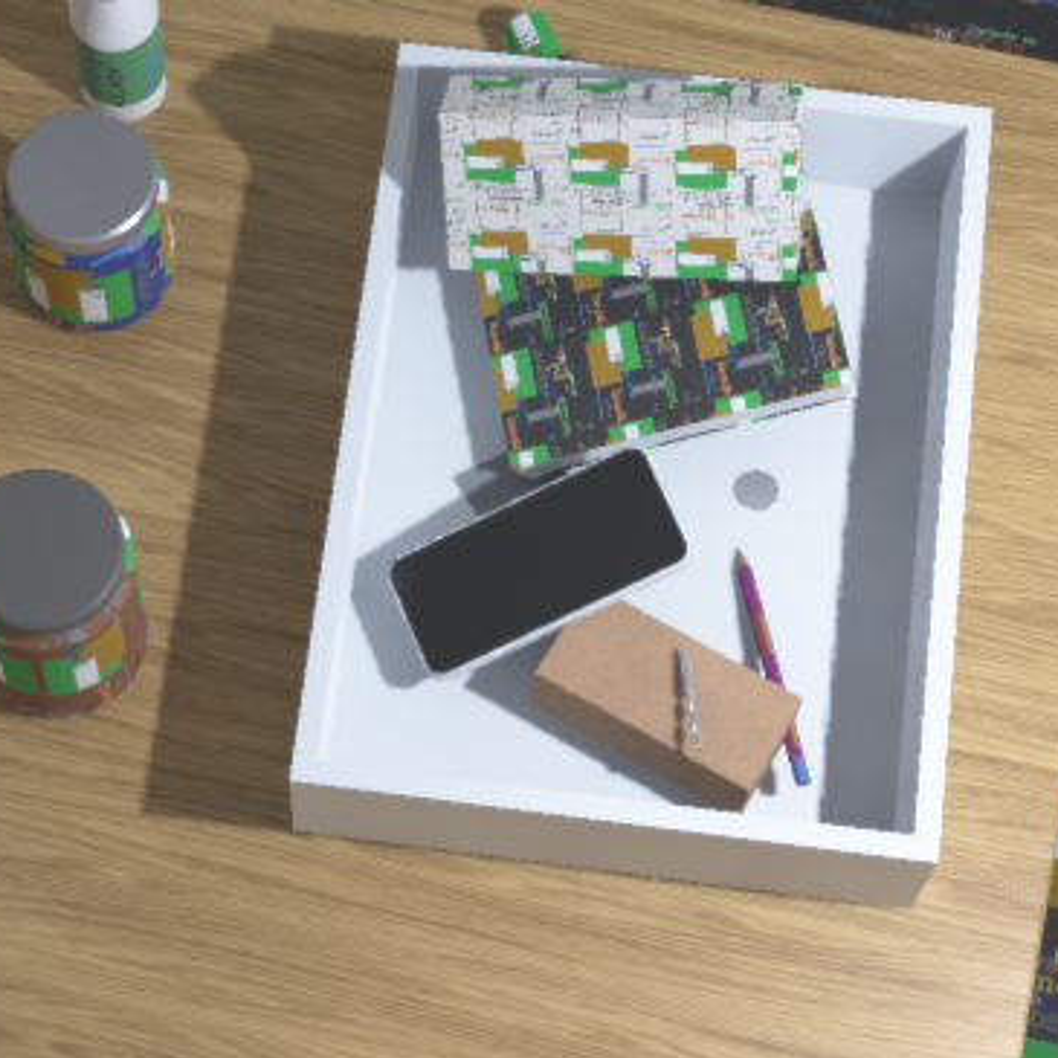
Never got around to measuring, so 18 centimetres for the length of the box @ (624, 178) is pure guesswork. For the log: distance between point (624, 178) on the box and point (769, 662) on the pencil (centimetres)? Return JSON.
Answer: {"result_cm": 25}
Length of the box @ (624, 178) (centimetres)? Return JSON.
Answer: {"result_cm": 17}
